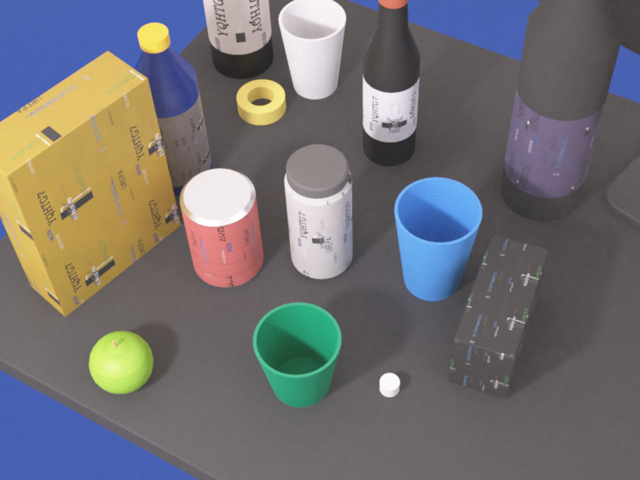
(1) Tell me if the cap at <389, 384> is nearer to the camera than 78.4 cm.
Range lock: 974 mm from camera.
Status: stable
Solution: nope
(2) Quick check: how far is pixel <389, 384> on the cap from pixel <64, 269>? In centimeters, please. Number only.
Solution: 33.6
